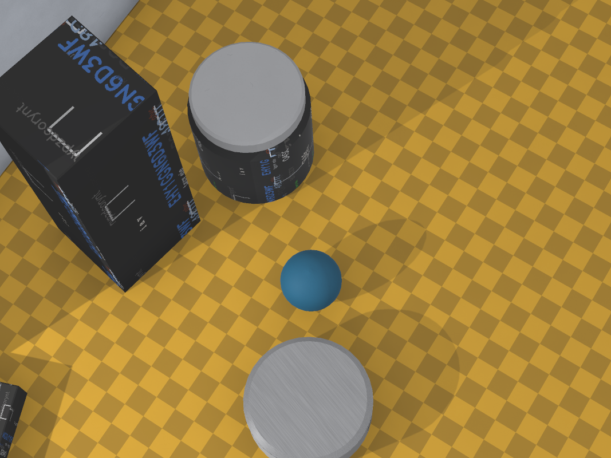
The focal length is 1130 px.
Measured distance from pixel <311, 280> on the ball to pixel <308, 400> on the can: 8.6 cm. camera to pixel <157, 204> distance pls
The depth is 79.6 cm.
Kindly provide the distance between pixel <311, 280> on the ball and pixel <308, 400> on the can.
I get 8.6 cm.
